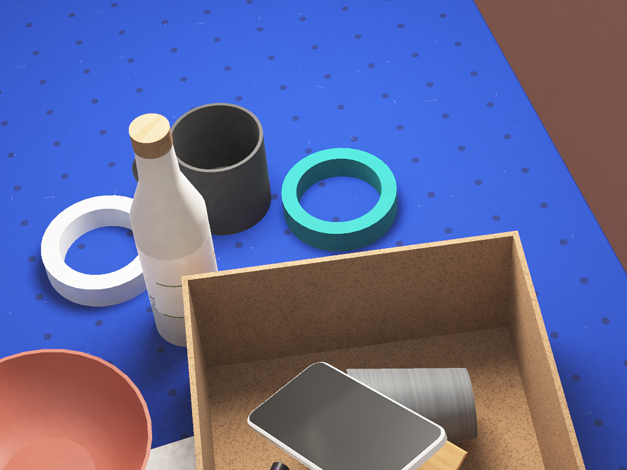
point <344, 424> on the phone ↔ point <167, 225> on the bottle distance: 20.7 centimetres.
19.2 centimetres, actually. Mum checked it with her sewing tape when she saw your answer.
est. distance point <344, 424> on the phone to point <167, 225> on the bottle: 19.2 centimetres.
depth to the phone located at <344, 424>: 93.9 centimetres.
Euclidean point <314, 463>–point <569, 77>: 169.7 centimetres.
